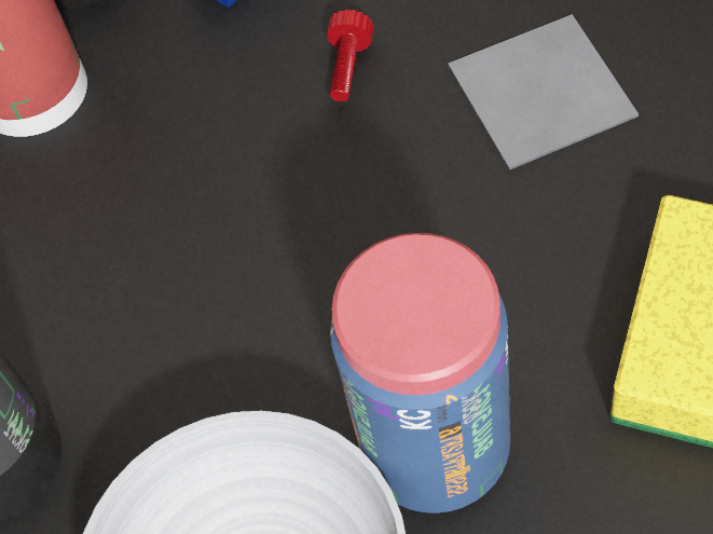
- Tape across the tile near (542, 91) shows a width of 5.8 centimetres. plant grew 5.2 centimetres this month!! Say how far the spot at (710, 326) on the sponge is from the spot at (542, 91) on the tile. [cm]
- roughly 13.6 centimetres
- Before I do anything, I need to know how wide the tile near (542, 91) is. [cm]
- 5.8 centimetres
